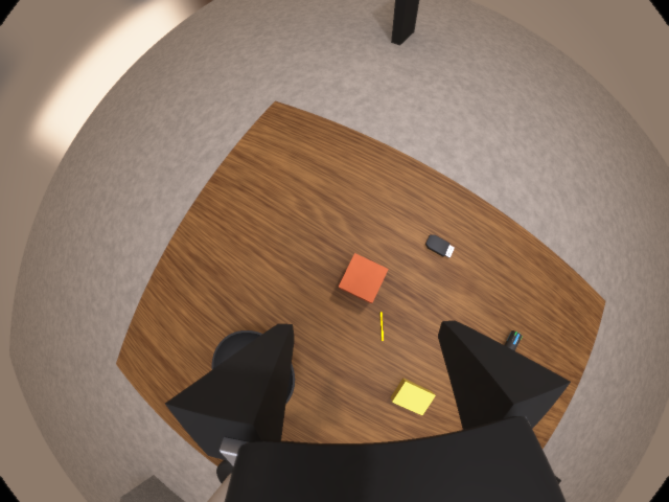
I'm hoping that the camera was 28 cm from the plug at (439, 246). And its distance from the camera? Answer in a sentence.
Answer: Seen from the camera, the plug at (439, 246) lies at a depth of 34.1 cm.
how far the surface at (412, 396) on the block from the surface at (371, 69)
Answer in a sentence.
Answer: Between the surface at (412, 396) on the block and the surface at (371, 69), the distance is 207.5 cm.
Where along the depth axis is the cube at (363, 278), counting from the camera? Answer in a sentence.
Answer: Measured from the camera, the cube at (363, 278) is 30.2 cm away.
